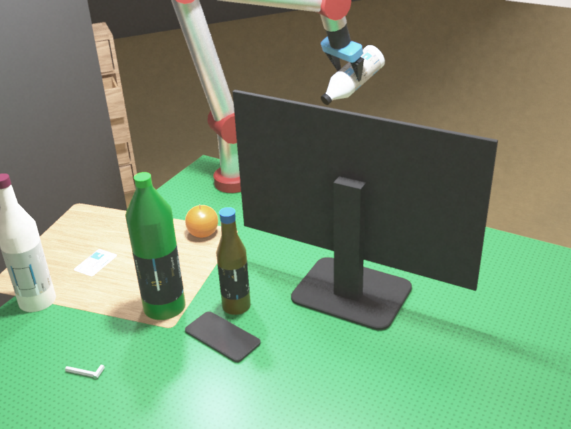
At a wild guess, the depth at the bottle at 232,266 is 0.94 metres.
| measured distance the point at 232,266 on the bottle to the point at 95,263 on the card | 0.4 metres |
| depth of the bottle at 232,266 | 1.38 metres |
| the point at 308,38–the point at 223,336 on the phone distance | 3.61 metres |
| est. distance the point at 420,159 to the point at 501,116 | 2.56 metres |
